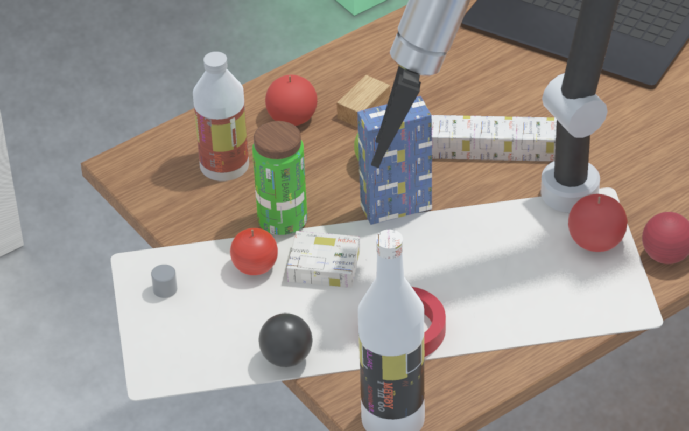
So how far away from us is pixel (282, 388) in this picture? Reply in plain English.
About 371 centimeters from the camera.

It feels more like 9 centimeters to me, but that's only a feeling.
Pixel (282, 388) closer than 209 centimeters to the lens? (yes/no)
No.

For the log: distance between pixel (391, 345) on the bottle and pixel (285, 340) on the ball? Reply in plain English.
I get 20 centimeters.

